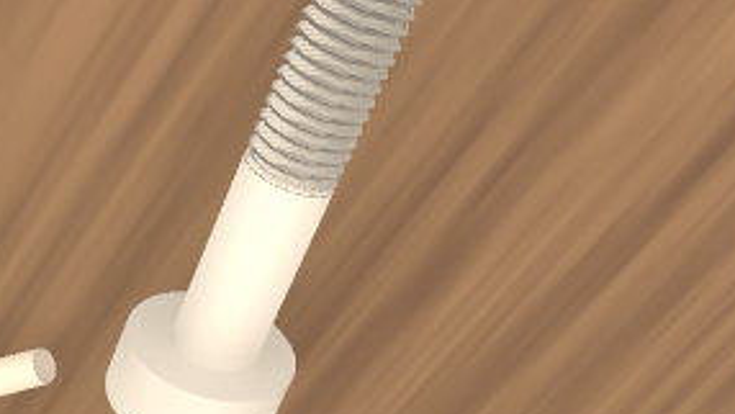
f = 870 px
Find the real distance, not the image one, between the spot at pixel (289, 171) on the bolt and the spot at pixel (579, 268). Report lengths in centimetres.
4.7 centimeters
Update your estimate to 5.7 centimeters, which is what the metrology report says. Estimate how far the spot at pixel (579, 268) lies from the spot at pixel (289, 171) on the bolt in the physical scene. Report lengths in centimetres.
5.7 centimeters
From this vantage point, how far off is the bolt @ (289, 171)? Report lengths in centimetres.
12.8 centimeters
